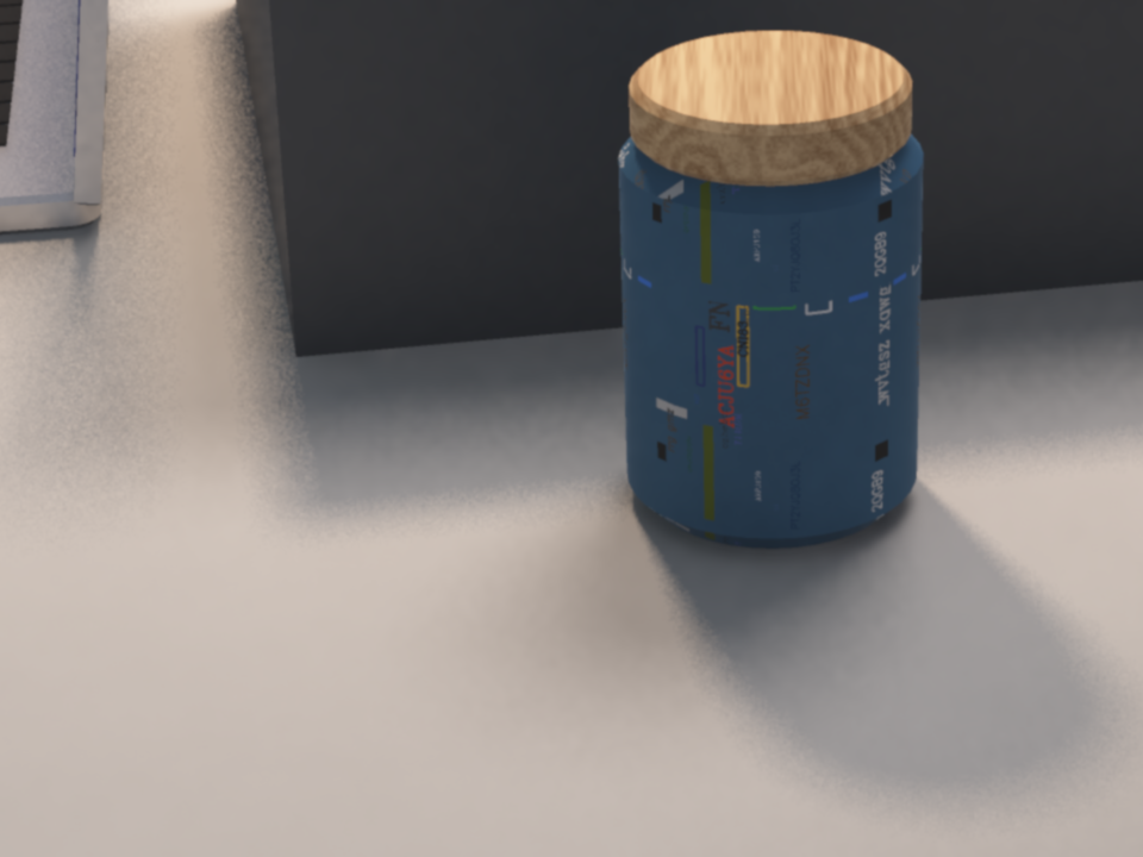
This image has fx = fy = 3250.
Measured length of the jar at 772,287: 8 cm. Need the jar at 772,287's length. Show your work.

Real size ≈ 8.0 cm (from the question)
Answer: 8.0 cm
